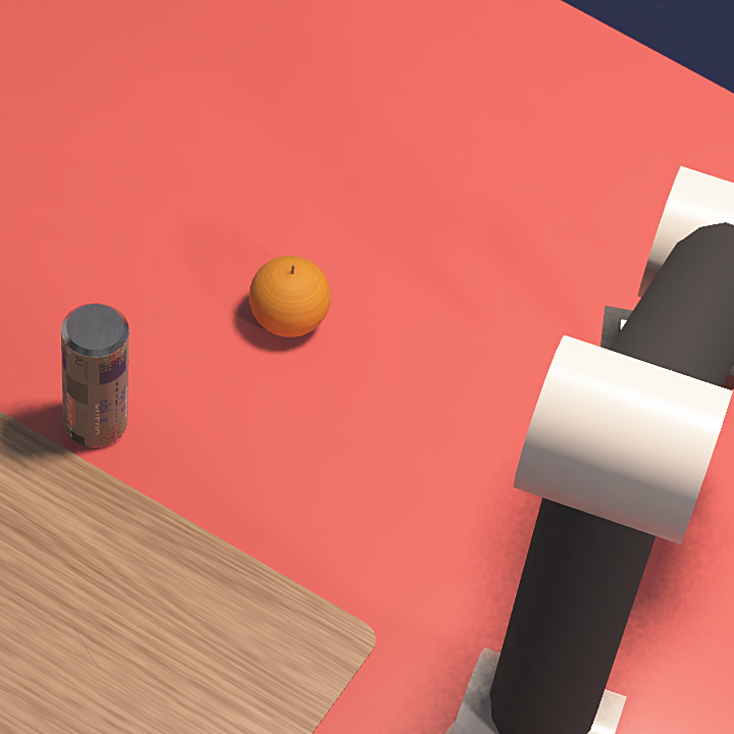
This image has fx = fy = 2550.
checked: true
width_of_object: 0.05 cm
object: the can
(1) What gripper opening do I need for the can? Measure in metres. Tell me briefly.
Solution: I think there's been a mix-up: it looks like 0.05 metres, not 0.05 cm.
